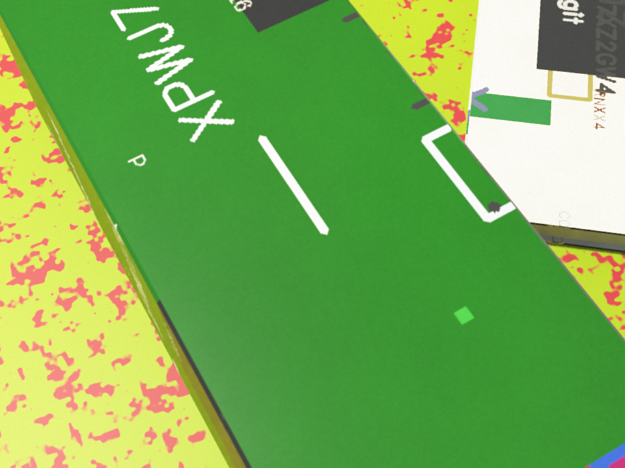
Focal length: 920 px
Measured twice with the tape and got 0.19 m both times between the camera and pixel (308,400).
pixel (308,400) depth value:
0.19 m.
